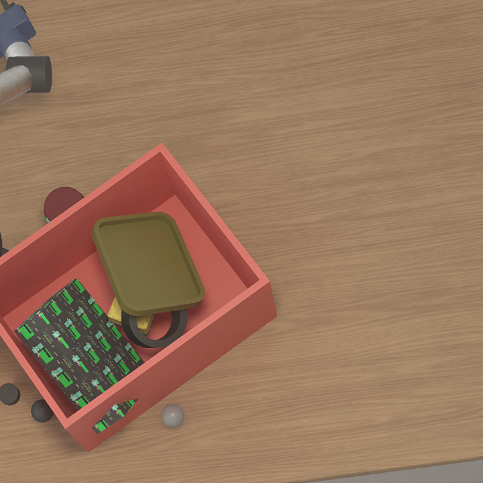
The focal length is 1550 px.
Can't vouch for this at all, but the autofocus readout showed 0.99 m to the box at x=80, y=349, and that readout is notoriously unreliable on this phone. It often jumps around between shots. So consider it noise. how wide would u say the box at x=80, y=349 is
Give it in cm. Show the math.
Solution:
Depth ≈ 251.3 cm
Edge pixels: (44, 303), (111, 386)
Span in the image = √((111 − 44)² + (386 − 303)²) = 107 px
True span = depth × span in the image ÷ focal length = 251.3 × 107 ÷ 1550 = 17.3 cm
